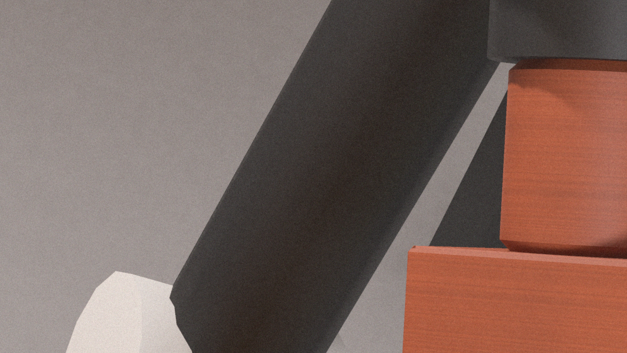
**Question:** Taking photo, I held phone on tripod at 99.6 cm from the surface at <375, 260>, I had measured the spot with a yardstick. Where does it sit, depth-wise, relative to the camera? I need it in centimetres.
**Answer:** 99.6 cm.

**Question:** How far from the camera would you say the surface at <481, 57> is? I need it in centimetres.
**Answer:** 94.3 cm.

